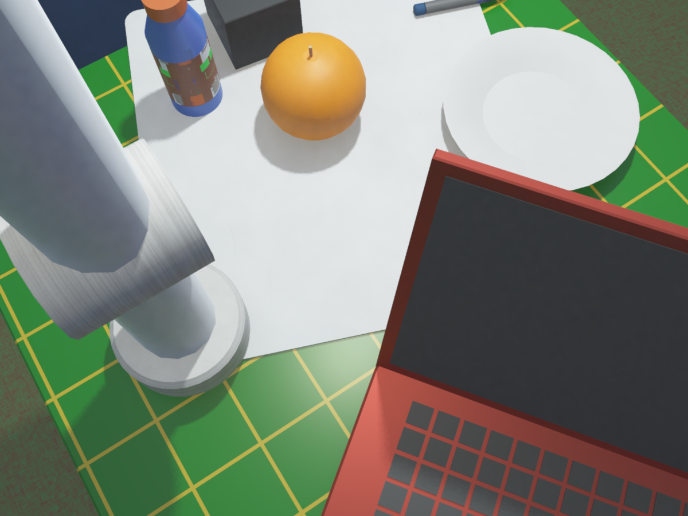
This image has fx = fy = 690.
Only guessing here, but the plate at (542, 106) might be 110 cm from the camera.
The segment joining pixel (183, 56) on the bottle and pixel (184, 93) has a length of 4.5 cm.
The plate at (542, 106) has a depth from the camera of 58 cm.
